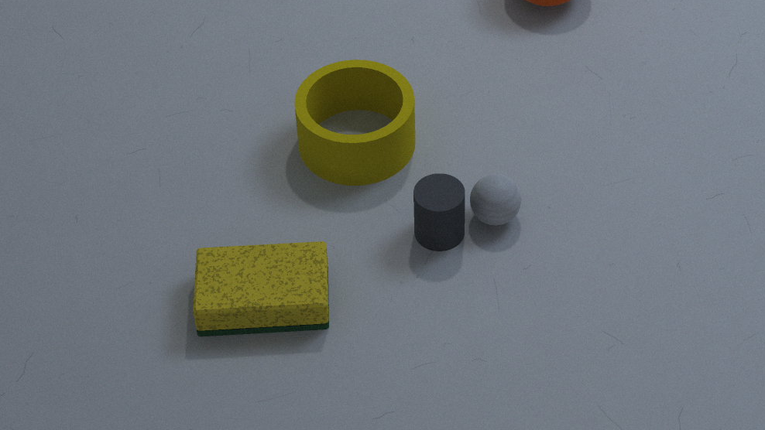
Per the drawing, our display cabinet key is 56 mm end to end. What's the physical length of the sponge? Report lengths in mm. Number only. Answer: 95
